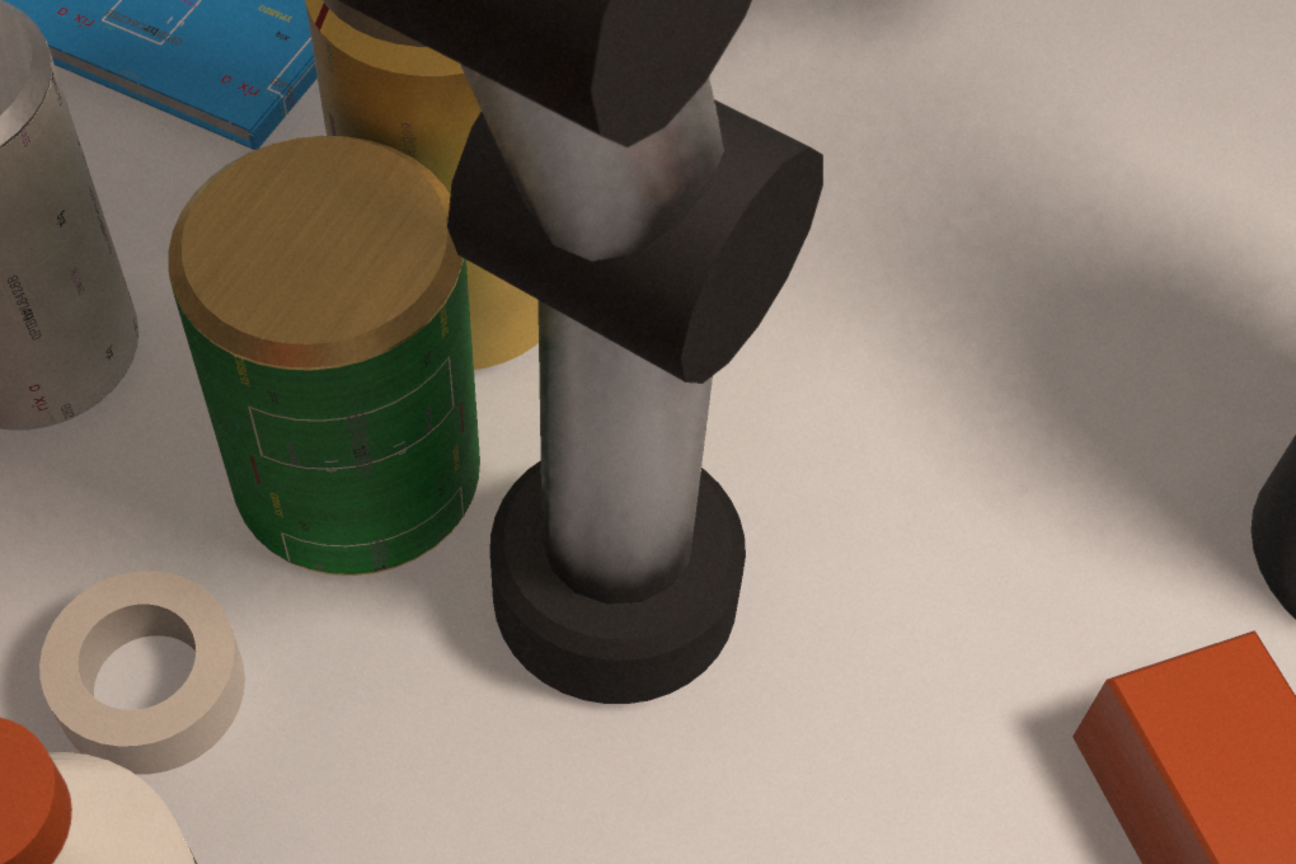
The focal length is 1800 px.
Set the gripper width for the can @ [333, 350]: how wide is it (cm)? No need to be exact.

7 centimeters

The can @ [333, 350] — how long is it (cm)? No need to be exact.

12 centimeters

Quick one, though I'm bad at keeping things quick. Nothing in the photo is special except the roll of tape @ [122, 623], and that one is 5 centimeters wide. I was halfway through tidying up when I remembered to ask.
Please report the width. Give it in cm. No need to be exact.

5 centimeters

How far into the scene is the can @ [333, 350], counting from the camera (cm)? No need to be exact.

41 centimeters

